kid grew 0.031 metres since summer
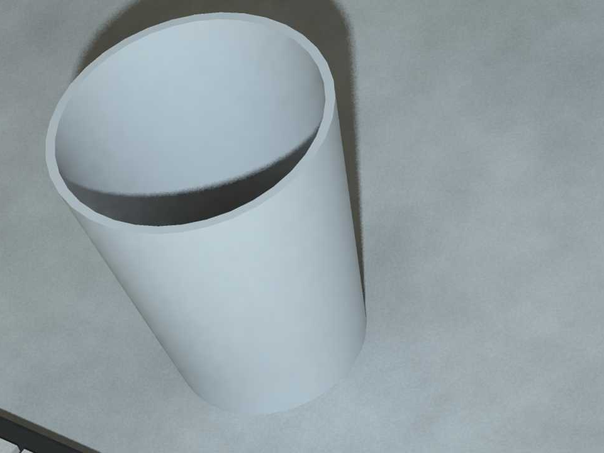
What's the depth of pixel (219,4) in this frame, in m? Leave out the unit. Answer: 1.102
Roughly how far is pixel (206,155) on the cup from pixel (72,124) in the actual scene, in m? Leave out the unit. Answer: 0.058
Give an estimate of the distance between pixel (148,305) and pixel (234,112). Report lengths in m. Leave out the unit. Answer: 0.074
